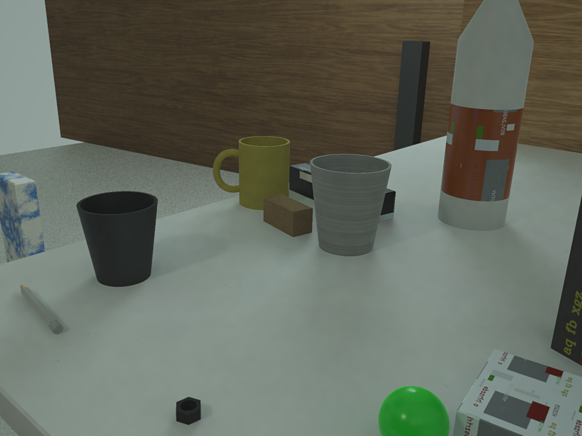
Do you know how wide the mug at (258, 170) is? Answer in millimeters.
106 mm

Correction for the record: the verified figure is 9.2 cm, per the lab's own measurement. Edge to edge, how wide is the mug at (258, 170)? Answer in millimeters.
92 mm

